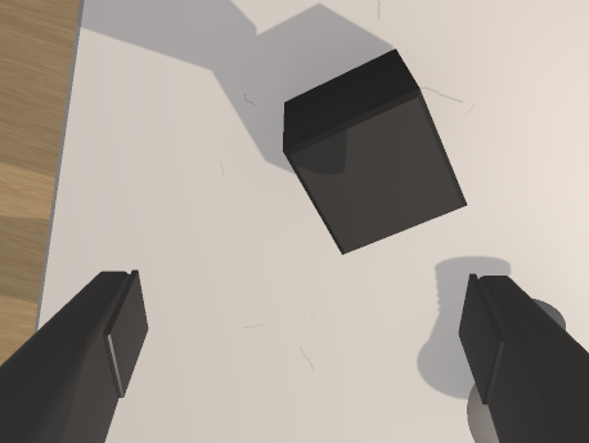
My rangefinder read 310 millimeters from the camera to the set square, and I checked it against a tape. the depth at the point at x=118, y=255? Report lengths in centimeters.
20.6 centimeters
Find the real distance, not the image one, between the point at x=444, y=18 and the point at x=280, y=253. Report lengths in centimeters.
10 centimeters
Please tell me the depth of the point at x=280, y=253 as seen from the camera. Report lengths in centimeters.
20.5 centimeters
